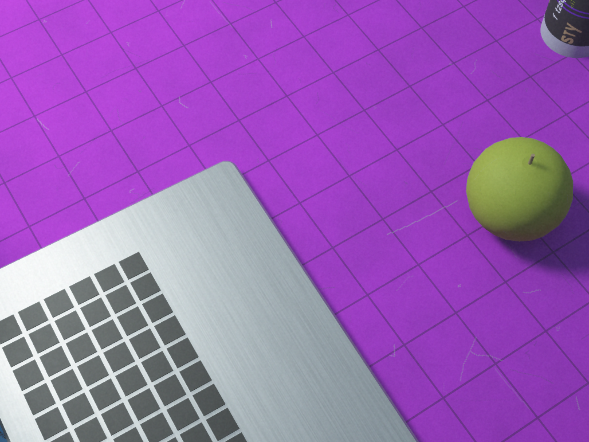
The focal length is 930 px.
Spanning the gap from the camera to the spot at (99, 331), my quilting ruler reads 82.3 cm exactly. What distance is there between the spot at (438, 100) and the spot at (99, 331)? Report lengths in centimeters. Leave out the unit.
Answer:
41.7
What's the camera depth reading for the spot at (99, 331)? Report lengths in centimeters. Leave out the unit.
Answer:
82.3
